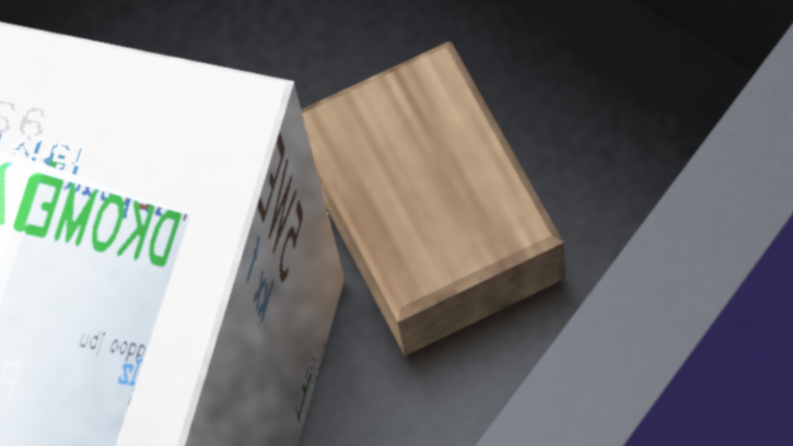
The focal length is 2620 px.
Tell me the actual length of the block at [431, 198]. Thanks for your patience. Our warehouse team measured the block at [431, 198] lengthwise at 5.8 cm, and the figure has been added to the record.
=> It's 5.8 cm long.
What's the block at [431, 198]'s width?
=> 4.1 cm wide.
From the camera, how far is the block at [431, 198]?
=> 56.5 cm.
